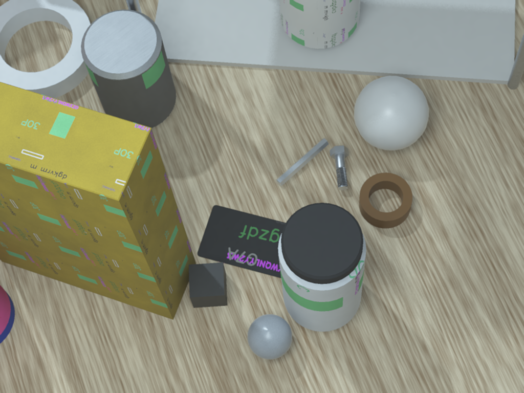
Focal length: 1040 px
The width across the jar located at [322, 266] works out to 7 centimeters.
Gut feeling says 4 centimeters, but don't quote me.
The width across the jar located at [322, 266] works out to 7 centimeters.
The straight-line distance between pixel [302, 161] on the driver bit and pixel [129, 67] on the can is 19 centimeters.
